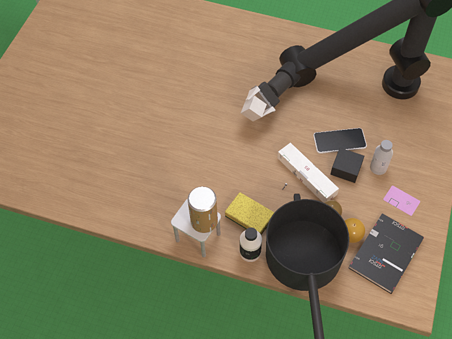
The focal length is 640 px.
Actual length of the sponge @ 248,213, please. 0.11 m
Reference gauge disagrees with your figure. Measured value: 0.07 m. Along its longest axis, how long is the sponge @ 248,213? 0.07 m
